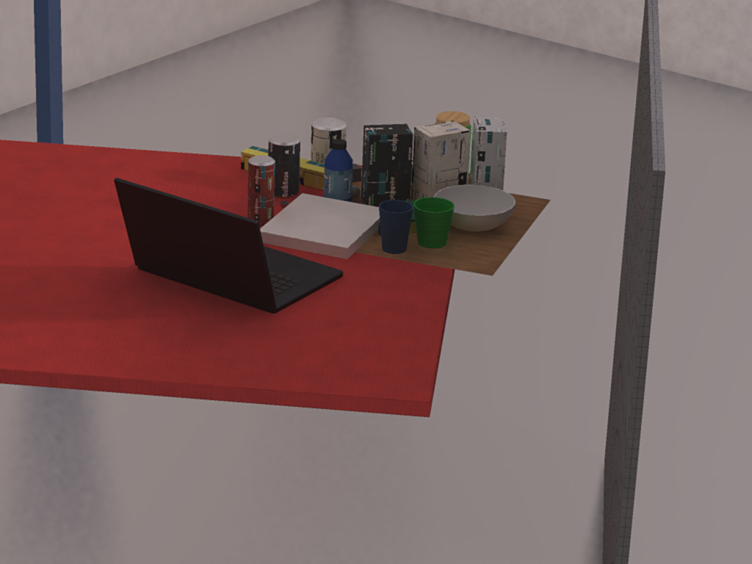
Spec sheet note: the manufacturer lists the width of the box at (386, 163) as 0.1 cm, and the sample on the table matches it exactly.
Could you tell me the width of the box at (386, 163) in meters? 0.1 cm can't be right. It looks like about 0.1 meters.
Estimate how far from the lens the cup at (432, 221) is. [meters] 4.48 meters
